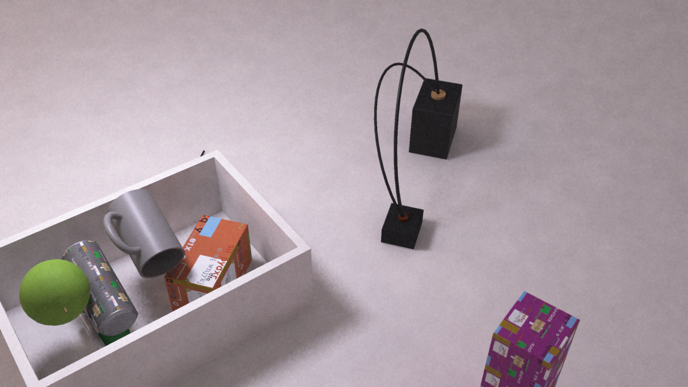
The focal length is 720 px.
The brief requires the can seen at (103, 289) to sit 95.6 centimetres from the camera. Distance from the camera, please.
94.2 centimetres

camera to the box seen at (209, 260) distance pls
100.7 centimetres

